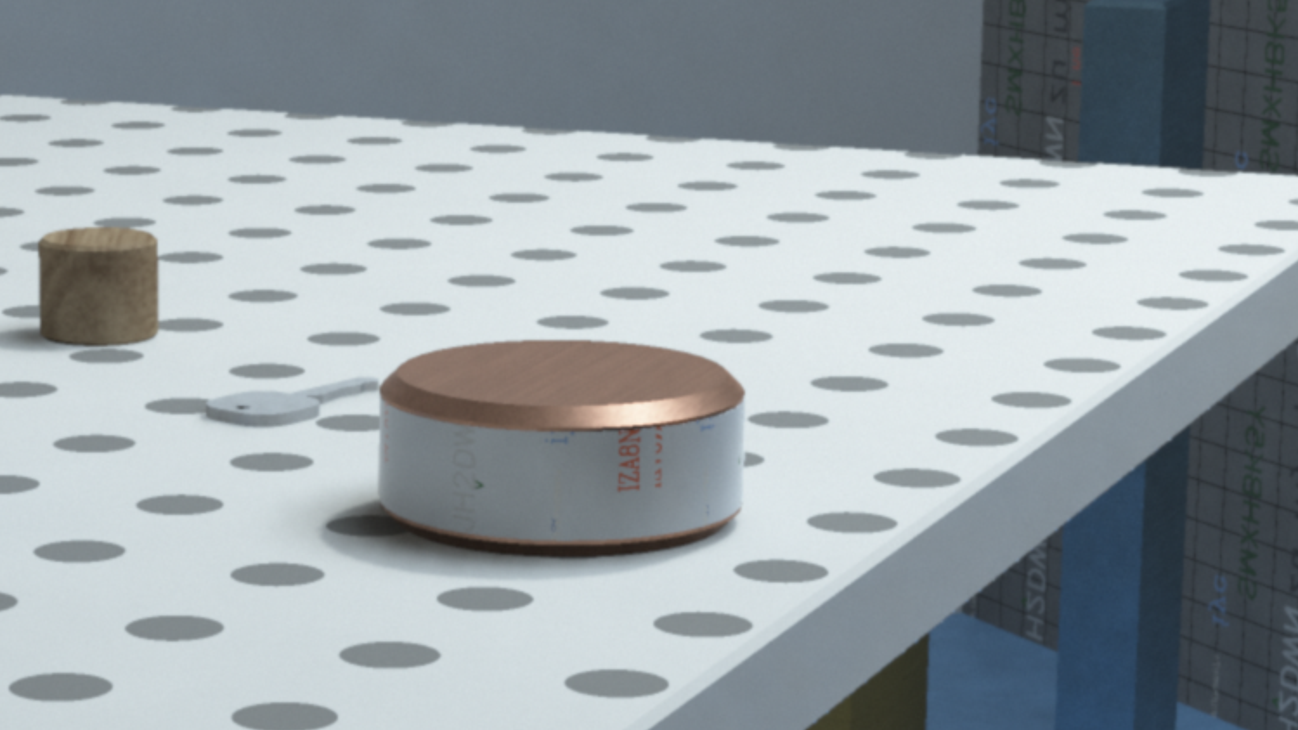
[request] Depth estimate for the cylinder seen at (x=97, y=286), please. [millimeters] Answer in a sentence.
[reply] Along the camera's viewing axis, the cylinder seen at (x=97, y=286) is 1174 millimeters out.
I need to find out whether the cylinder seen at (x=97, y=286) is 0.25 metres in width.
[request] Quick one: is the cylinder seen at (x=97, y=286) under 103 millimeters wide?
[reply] Yes
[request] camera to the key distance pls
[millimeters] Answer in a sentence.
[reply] The distance between the lens and the key is 1086 millimeters.
